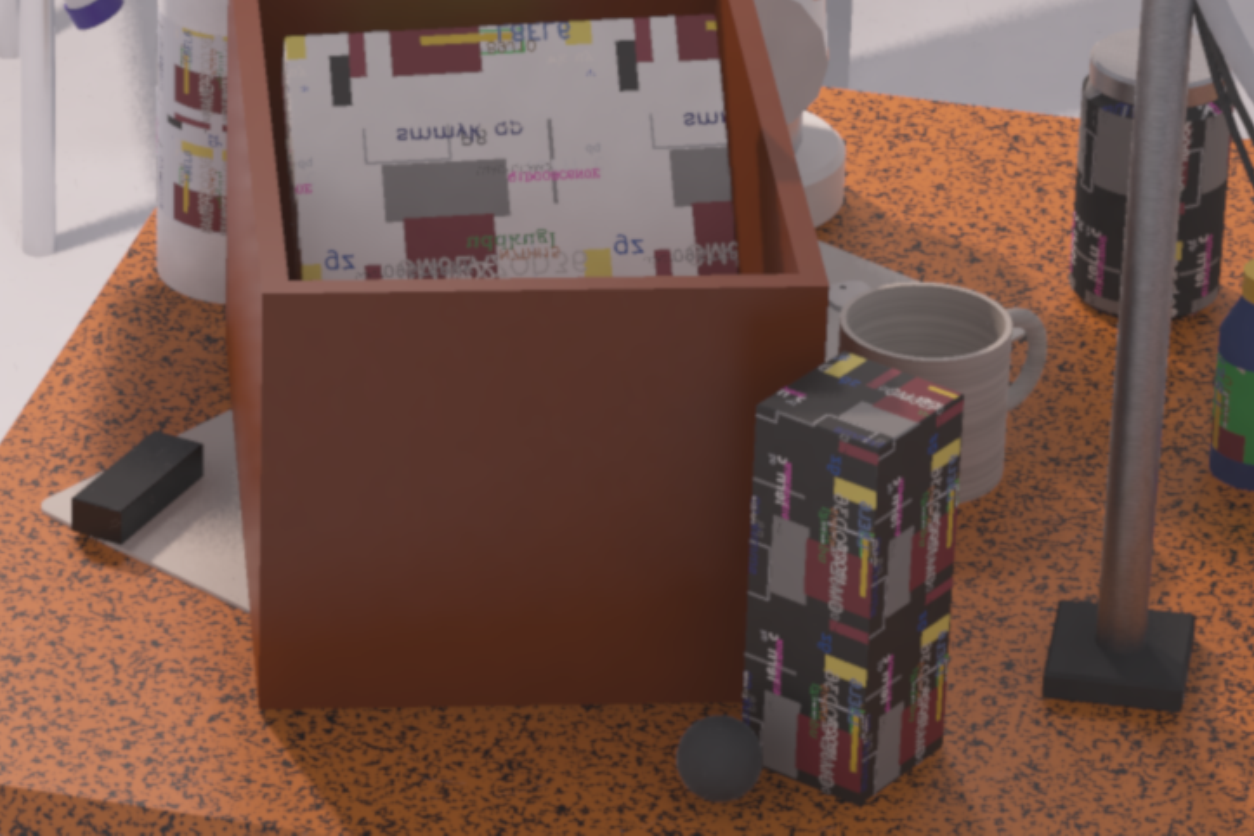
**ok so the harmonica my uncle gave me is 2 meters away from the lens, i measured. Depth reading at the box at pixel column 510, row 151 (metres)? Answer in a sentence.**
Seen from the camera, the box at pixel column 510, row 151 lies at a depth of 3.24 meters.

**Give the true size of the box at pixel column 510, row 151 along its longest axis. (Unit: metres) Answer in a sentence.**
The longest visible dimension of the box at pixel column 510, row 151 is 0.21 meters.

